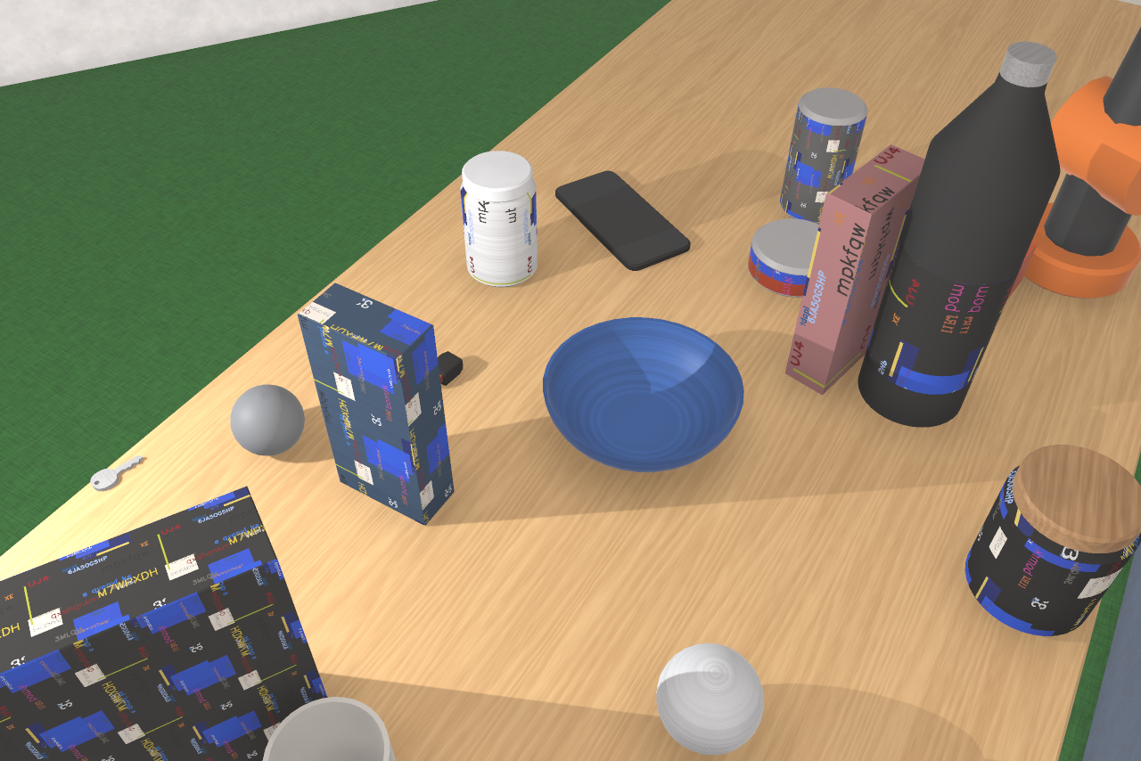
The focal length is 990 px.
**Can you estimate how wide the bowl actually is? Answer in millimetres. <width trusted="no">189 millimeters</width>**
161 millimeters

